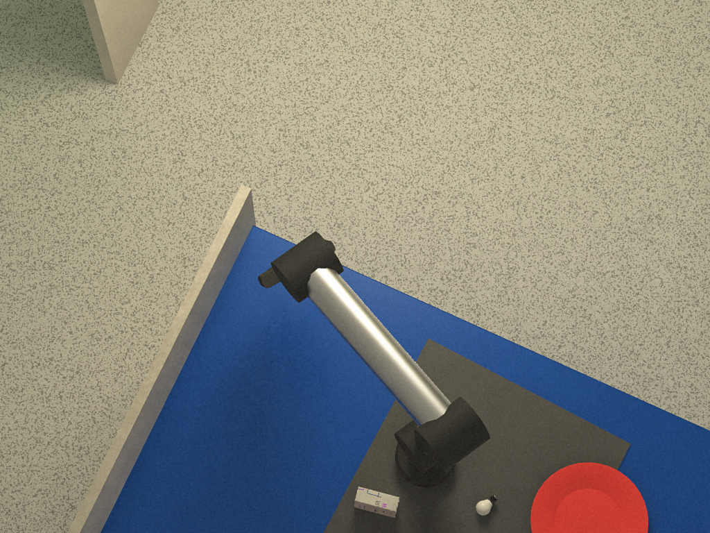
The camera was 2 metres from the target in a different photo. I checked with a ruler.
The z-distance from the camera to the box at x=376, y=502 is 4.04 metres.
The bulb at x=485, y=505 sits 4.09 metres from the camera.
